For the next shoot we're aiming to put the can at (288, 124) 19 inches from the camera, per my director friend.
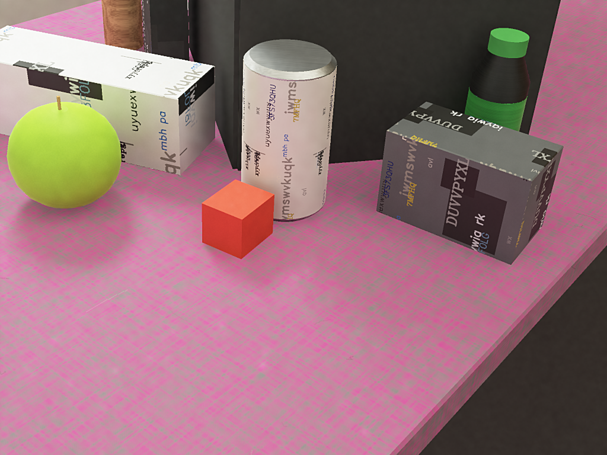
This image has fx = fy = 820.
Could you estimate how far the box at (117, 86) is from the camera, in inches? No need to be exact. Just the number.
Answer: 25
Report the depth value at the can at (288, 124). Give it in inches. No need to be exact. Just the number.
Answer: 22
